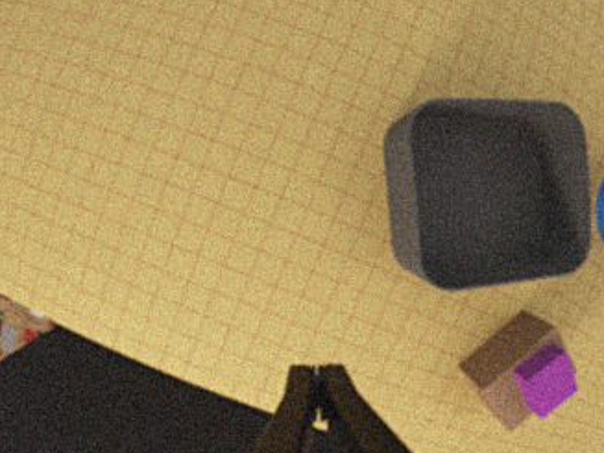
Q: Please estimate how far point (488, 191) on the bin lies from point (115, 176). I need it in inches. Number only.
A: 12.3
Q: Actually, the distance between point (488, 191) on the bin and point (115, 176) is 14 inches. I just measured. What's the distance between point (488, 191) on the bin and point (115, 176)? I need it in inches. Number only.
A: 14
